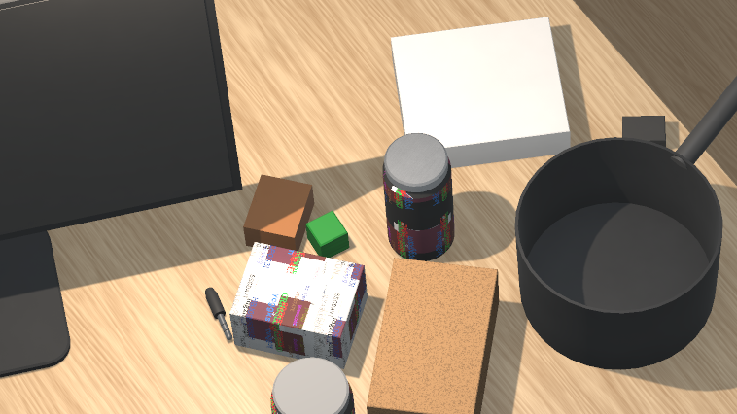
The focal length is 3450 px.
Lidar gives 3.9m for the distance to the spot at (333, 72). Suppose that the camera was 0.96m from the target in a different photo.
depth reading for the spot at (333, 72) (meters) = 3.9
